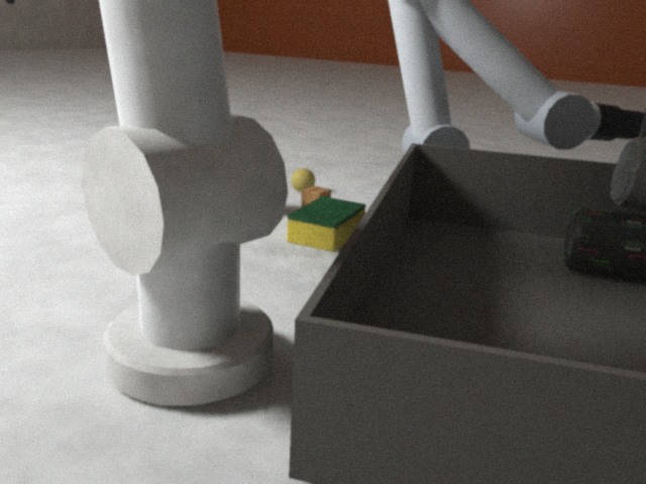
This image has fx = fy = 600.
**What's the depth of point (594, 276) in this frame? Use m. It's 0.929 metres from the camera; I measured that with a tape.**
0.929 metres

